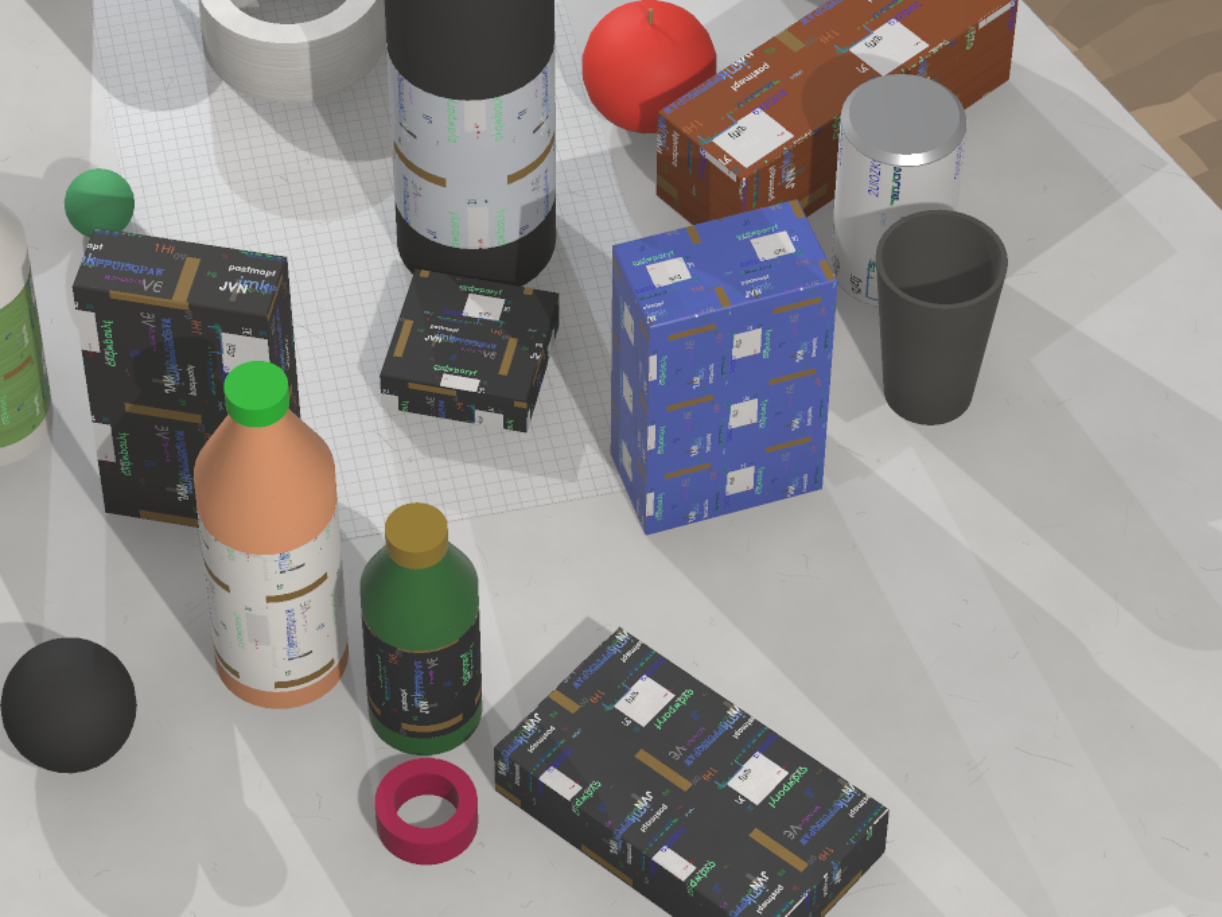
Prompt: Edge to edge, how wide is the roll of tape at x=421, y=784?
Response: 5 centimeters.

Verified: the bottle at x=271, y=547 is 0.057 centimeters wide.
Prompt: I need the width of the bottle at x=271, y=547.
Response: That 0.057 centimeters doesn't fit this picture. I'd estimate 7 centimeters.

